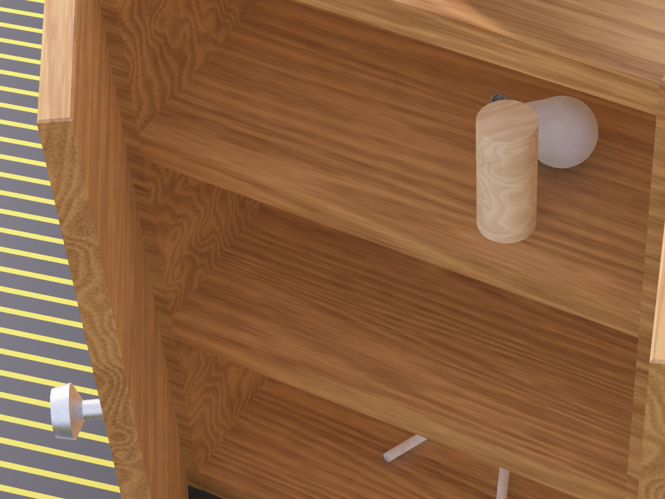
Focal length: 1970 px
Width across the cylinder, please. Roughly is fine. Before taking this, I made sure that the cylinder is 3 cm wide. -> 3 cm.
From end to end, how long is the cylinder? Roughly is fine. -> Around 8 cm.
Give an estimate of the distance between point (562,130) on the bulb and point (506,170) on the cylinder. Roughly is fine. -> Around 6 cm.
